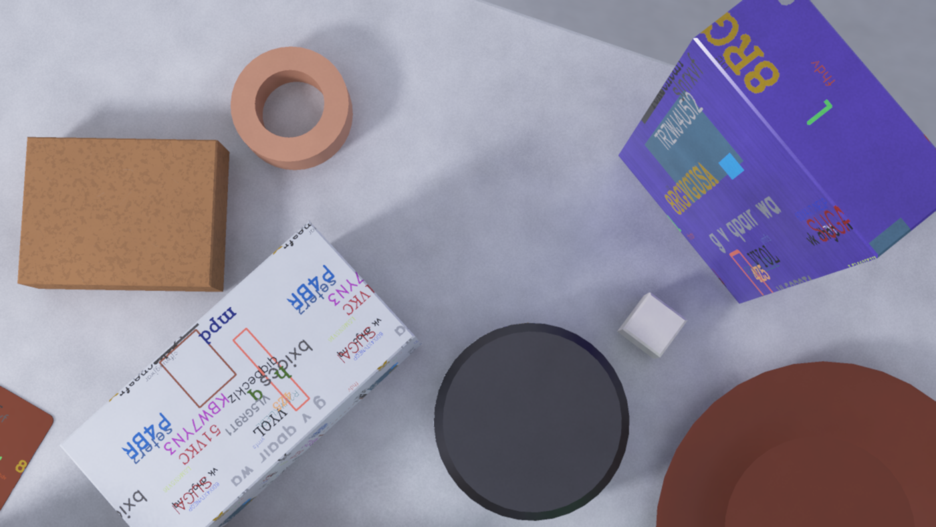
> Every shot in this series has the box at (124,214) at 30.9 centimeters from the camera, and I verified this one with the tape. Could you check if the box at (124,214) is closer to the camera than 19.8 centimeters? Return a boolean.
false
